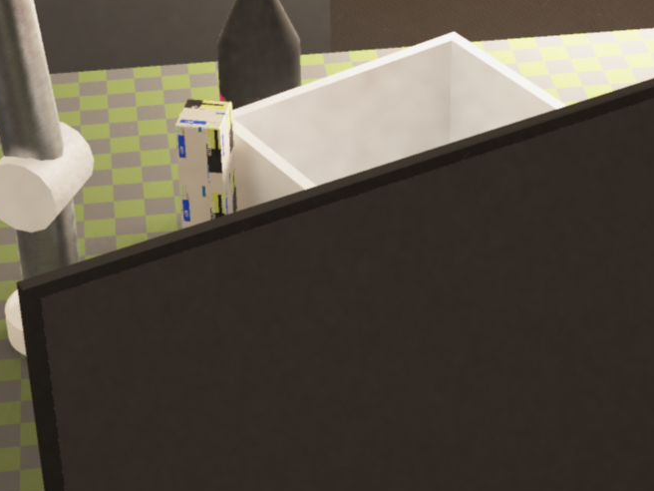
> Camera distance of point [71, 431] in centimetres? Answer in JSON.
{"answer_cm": 105.6}
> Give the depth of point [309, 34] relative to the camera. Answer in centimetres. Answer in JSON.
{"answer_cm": 284}
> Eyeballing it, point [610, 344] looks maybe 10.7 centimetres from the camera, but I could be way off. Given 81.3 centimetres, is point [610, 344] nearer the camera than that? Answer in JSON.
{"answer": false}
